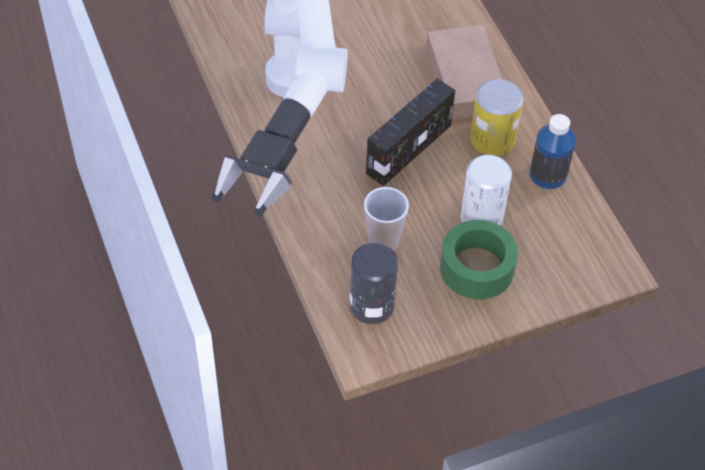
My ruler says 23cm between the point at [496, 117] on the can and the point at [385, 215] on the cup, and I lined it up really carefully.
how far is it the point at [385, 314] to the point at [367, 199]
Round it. Straight line: 17cm.
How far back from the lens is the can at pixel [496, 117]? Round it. Depth: 206cm.
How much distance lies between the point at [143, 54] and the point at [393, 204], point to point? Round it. Straight line: 133cm.
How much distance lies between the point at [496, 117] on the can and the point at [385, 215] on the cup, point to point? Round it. It comes to 23cm.
